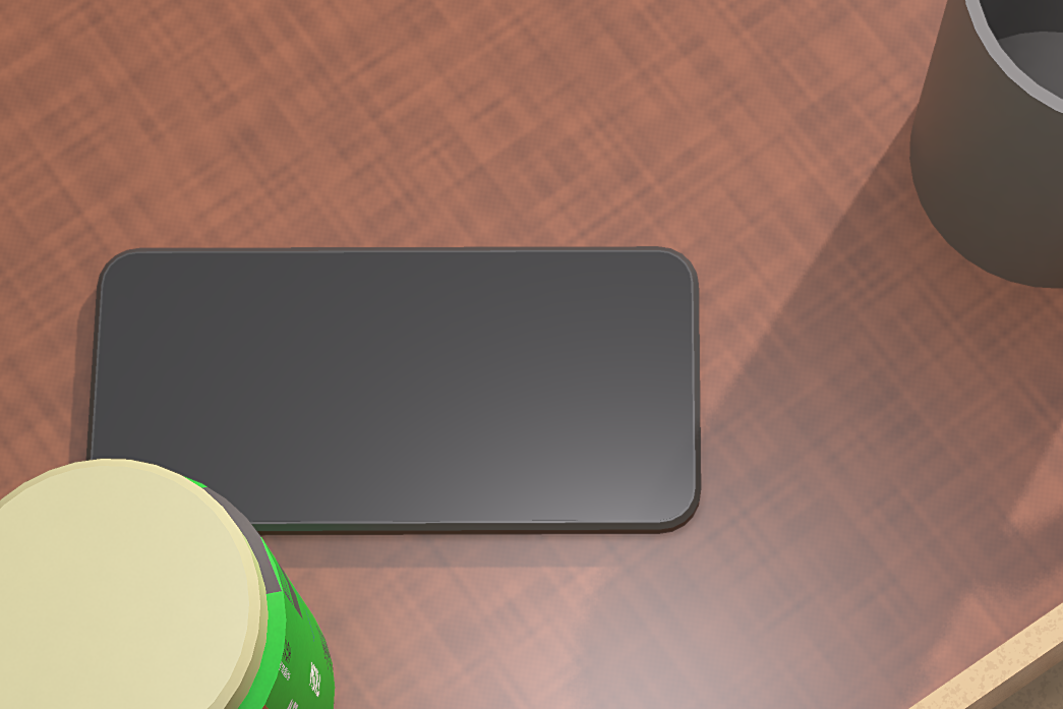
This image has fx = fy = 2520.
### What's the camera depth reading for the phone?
635 millimetres

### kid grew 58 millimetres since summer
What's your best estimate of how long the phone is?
153 millimetres

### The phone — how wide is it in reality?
74 millimetres

